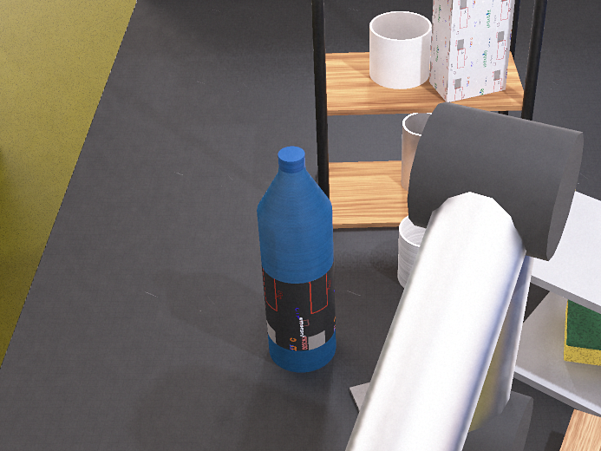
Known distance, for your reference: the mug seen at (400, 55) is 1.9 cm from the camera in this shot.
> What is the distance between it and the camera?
About 135 cm, going by the photo. Is 1.9 cm a typo?
